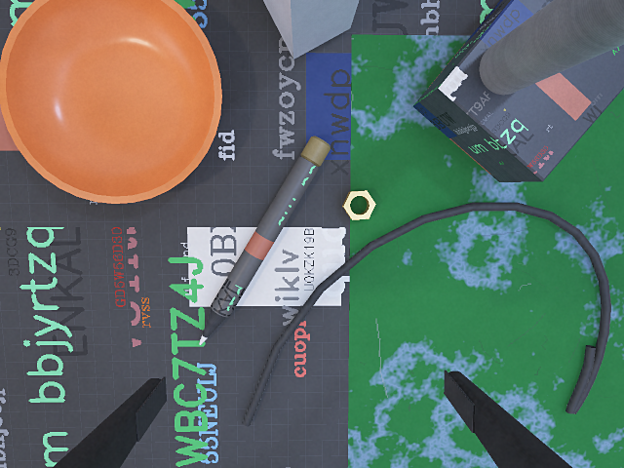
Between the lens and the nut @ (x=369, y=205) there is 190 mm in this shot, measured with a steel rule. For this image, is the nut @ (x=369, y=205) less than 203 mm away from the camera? Yes.
